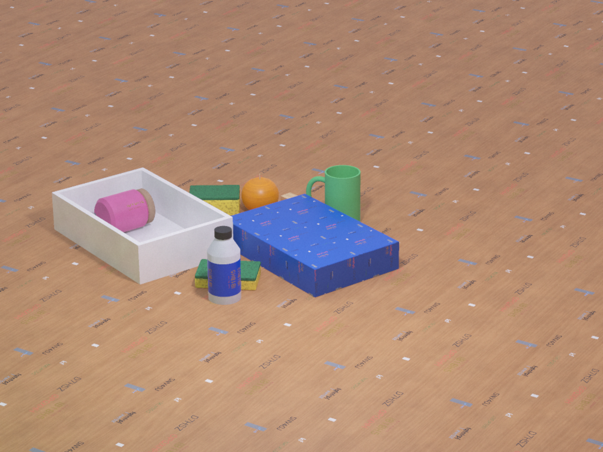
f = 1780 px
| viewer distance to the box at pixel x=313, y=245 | 3.13 m. |
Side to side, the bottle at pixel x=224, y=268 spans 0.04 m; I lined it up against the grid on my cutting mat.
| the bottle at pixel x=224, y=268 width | 0.04 m. |
